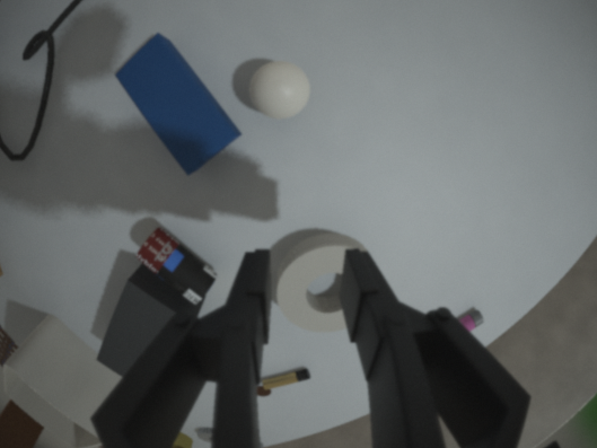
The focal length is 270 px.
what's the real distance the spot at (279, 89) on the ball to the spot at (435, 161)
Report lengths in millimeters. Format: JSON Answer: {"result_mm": 111}
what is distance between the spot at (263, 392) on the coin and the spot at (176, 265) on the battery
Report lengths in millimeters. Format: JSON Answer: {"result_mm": 167}
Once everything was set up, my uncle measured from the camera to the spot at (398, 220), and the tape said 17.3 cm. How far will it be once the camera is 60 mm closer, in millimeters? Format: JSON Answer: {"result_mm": 113}
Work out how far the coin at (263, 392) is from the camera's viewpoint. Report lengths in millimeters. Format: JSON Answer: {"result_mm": 231}
